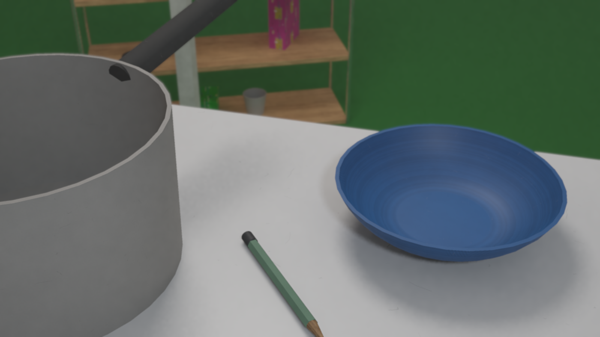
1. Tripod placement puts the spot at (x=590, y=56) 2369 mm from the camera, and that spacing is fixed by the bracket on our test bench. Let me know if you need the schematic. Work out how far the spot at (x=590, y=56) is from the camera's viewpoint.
2369 mm
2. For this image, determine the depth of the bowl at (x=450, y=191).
445 mm
